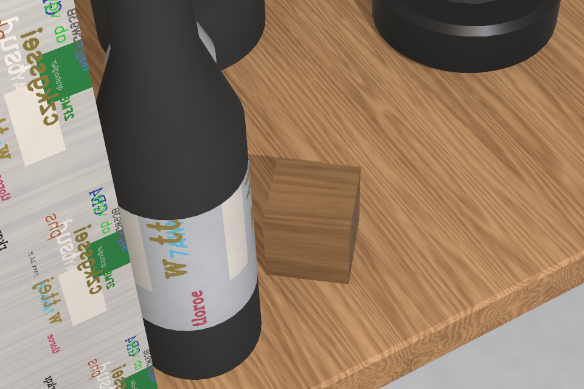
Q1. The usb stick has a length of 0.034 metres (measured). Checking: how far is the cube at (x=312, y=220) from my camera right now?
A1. 0.534 metres

